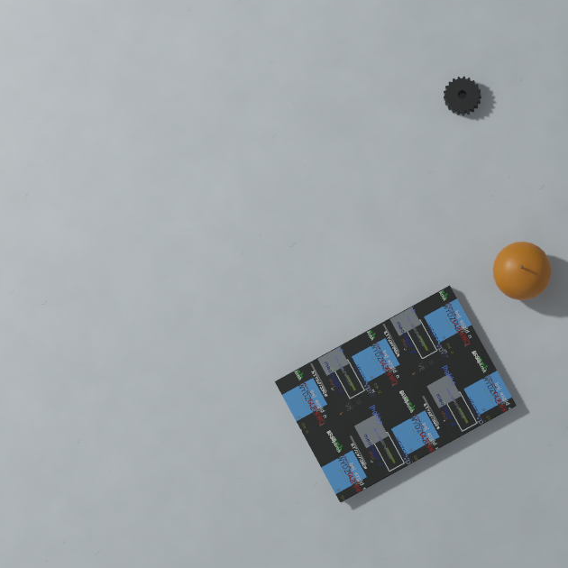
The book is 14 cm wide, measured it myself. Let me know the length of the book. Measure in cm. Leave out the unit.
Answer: 20
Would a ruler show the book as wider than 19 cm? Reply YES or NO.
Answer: NO.
